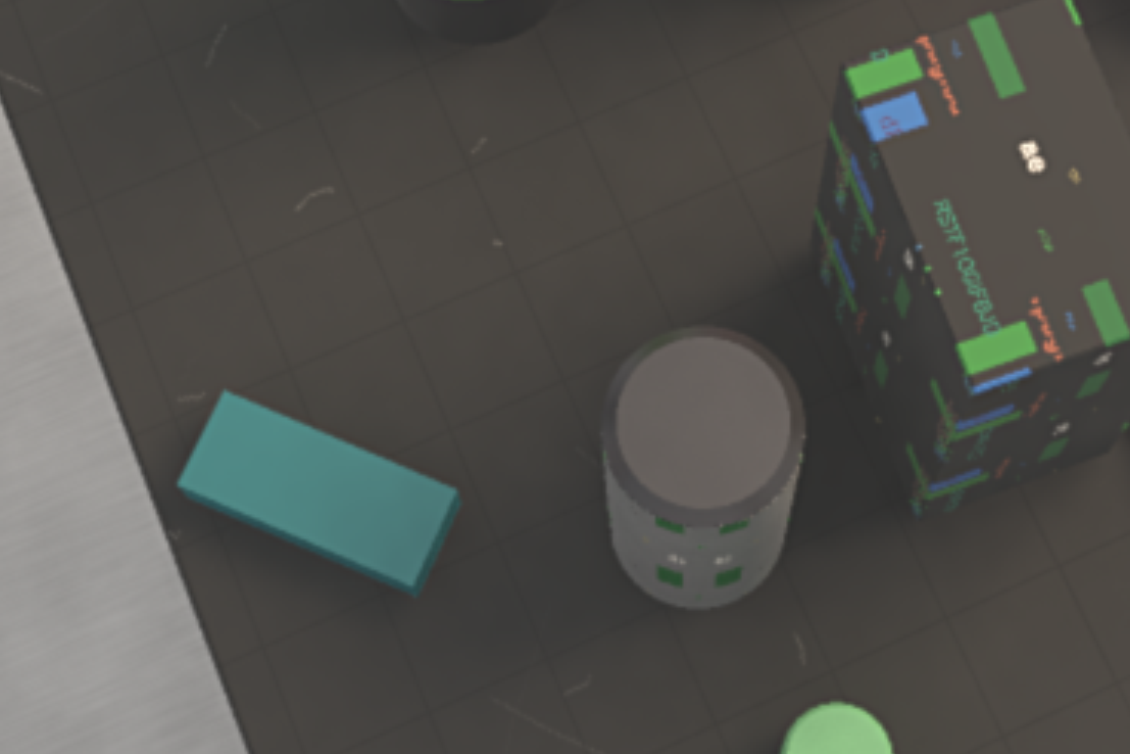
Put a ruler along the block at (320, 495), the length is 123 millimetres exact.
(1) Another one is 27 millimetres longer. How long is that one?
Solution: 150 millimetres
